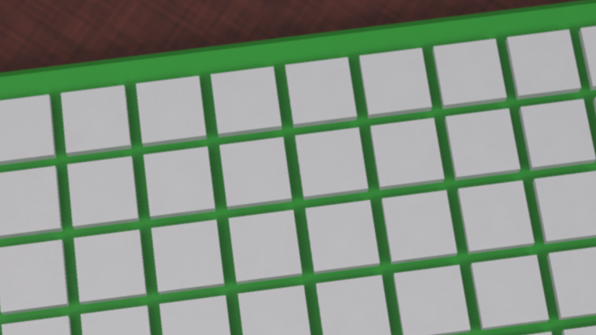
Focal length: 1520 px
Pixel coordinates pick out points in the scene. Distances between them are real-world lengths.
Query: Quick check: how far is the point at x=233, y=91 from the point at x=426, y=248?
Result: 6.2 cm
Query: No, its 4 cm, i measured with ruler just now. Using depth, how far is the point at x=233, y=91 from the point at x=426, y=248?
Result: 4 cm
